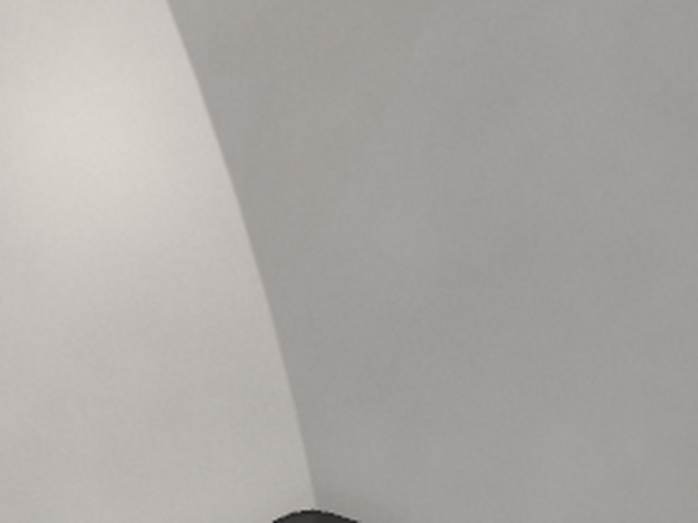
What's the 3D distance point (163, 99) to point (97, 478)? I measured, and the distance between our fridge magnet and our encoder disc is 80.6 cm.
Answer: About 6 cm
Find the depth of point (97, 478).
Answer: About 15.9 cm
